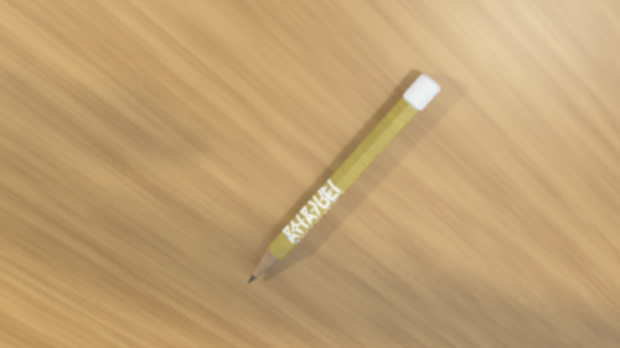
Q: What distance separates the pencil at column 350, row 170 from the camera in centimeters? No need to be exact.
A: 22
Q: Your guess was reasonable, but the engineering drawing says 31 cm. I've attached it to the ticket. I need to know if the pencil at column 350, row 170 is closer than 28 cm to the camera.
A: No.
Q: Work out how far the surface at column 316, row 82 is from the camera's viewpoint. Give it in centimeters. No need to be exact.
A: 30
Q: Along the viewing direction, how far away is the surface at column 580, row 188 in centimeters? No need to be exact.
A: 35
